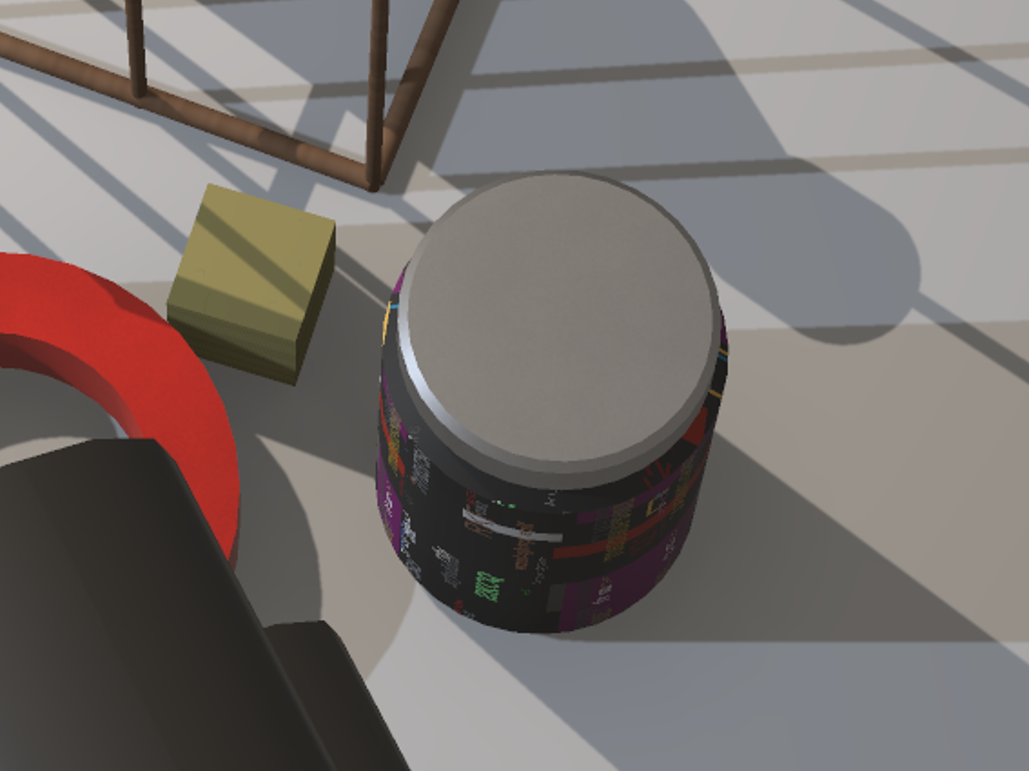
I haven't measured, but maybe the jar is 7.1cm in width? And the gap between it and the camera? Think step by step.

Physical span ≈ 7.2 cm
Edges: (379, 390), (718, 413)
Apparent span = √((718 - 379)² + (413 - 390)²) = 340 px
Focal length ≈ 5020 px
Depth = focal length × physical span / apparent span = 5020 × 7.2 / 340 = 106.3 cm
